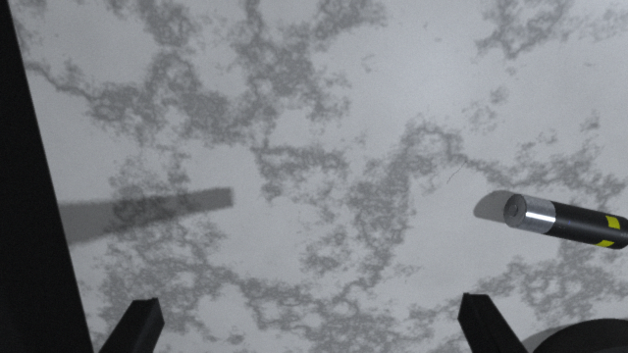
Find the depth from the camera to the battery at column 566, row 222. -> 8.6in
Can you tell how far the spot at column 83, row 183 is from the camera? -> 9in
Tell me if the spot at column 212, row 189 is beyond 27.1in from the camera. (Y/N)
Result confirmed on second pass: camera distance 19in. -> N
